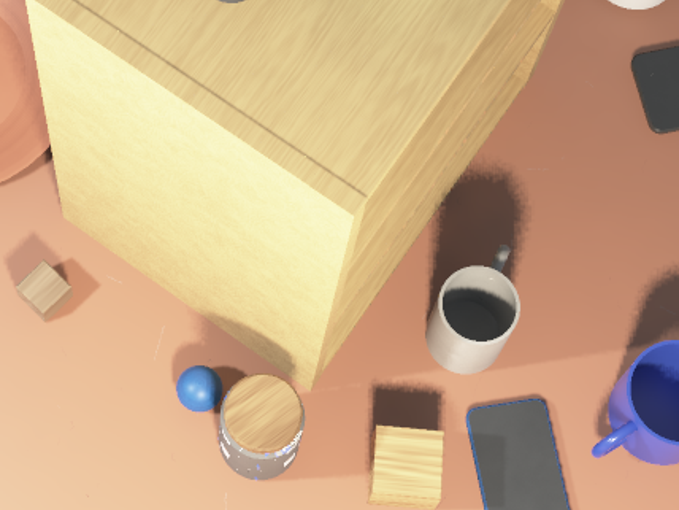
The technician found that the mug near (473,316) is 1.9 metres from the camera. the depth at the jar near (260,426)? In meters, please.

1.8

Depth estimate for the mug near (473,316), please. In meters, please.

1.9

